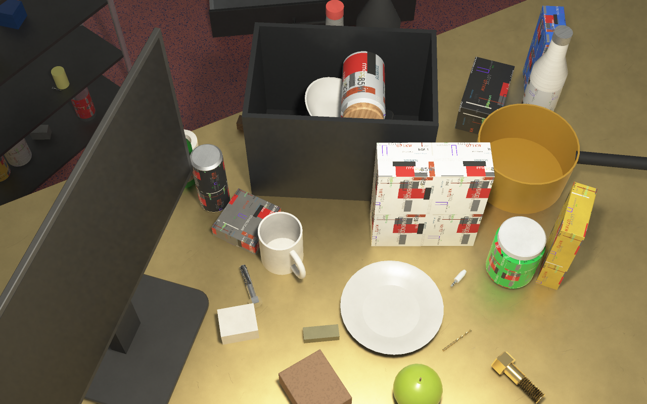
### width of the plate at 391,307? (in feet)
The width across the plate at 391,307 works out to 0.5 ft.

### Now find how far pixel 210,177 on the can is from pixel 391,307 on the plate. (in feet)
Straight-line distance, pixel 391,307 on the plate to pixel 210,177 on the can: 1.2 ft.

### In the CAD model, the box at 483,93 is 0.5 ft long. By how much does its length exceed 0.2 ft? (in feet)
Going by the figure you gave, it's 0.3 ft.

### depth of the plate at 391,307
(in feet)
The plate at 391,307 sits 4.7 ft from the camera.

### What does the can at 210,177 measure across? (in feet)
Measured across, the can at 210,177 comes to 0.2 ft.

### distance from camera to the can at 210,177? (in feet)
The distance between the lens and the can at 210,177 is 4.7 ft.

